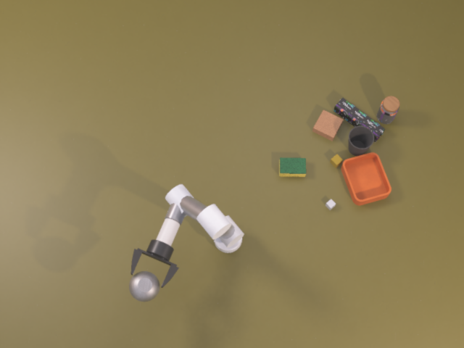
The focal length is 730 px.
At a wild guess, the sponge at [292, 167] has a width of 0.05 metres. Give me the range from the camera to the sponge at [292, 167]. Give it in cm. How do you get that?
Physical size ~ 6.3 cm
Edges: (292, 158), (292, 176)
Size in pixels = 176 - 158 = 18 px
Depth = focal length * physical size / size in pixels = 730 * 6.3 / 18 = 255.5 cm
